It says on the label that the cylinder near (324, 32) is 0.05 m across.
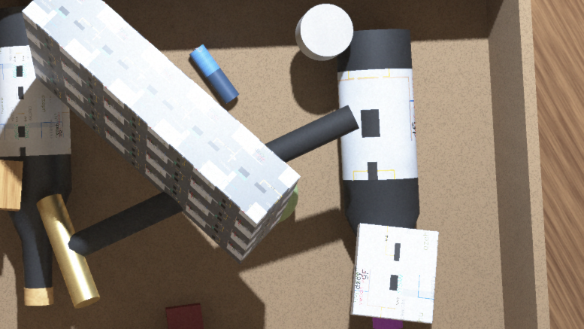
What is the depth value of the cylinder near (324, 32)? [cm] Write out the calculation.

True size ≈ 5.0 cm (your figure)
Edge pixels: (303, 53), (344, 11)
Size in pixels = sqrt((344 - 303)^2 + (53 - 11)^2) = 59 px
Focal length ≈ 1420 px
Distance from the camera = focal length * true size / size in pixels = 1420 * 5.0 / 59 = 120.3 cm
